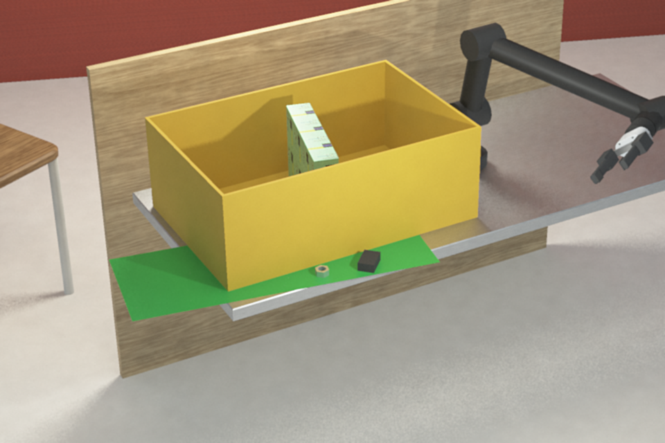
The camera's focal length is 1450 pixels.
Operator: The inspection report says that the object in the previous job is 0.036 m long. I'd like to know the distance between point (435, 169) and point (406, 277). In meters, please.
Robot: 1.06 m
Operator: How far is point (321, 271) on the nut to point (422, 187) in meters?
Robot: 0.29 m
